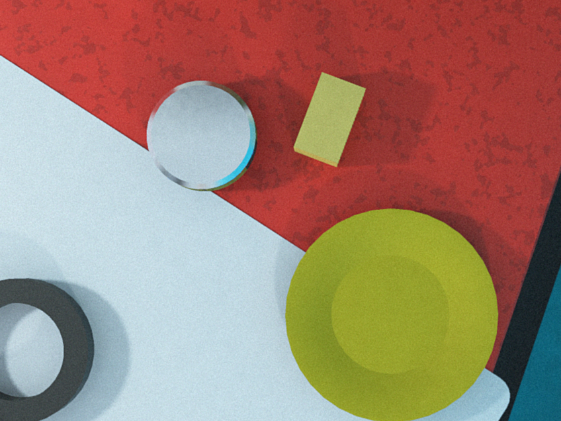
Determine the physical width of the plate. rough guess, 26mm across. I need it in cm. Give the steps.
Depth ≈ 87.6 cm
Edge pixels: (316, 390), (467, 240)
Apparent size = √((467 - 316)² + (390 - 240)²) = 213 px
Focal length ≈ 1120 px
True size = depth · apparent size / focal length = 87.6 · 213 / 1120 = 16.7 cm
